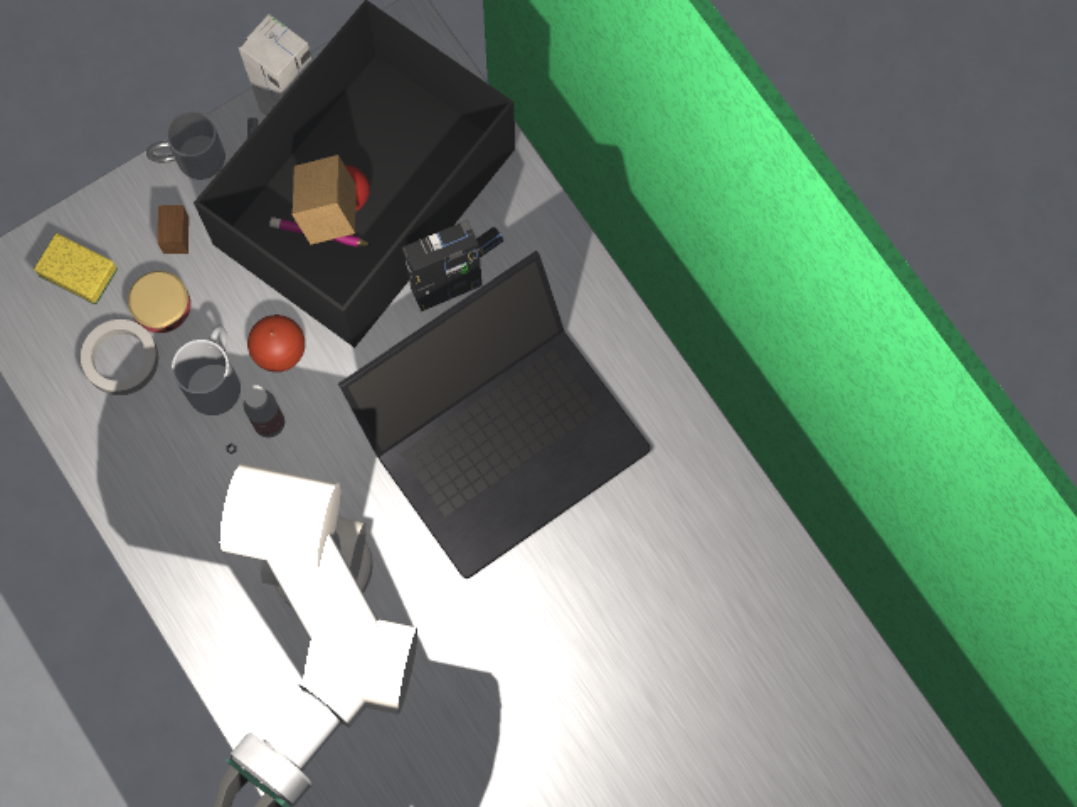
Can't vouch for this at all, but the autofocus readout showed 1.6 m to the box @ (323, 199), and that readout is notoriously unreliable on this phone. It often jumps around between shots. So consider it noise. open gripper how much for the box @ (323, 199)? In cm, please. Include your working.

Distance from the camera ≈ 270.1 cm
Endpoints: (293, 199), (354, 199)
Size in pixels = 354 - 293 = 61 px
Focal length ≈ 1960 px
True size = distance from the camera · size in pixels / focal length = 270.1 · 61 / 1960 = 8.4 cm
